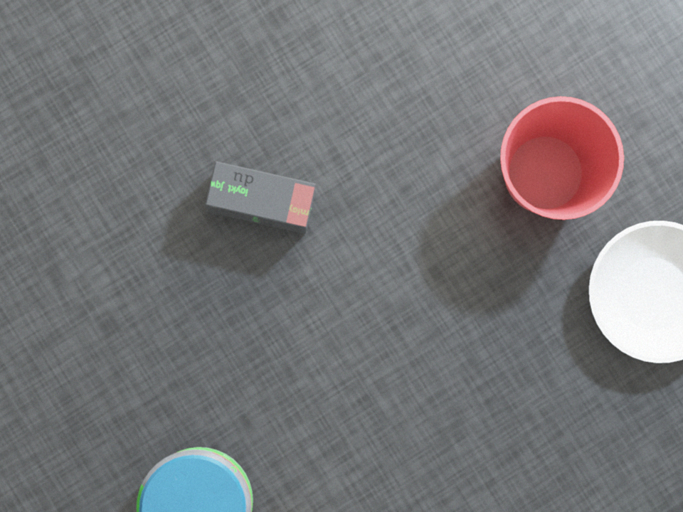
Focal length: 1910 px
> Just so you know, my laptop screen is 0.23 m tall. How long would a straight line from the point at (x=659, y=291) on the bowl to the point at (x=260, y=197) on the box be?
0.3 m
